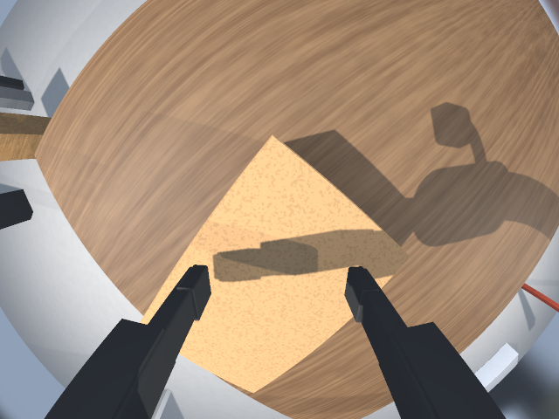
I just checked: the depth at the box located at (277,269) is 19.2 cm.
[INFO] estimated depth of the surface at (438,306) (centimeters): 31.5
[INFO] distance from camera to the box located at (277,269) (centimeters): 19.2
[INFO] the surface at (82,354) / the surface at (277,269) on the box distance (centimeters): 379.4
